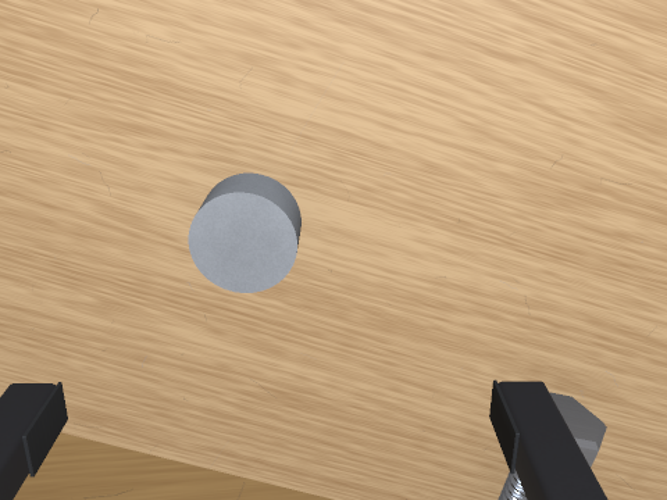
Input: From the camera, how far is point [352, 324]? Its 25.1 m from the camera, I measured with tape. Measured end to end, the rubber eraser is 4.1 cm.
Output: I think there's been a mix-up: it looks like 25.1 cm, not 25.1 m.
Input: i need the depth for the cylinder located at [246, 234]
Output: 21.4 cm
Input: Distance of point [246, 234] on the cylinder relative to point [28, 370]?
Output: 11.6 cm
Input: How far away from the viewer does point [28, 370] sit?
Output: 26.2 cm
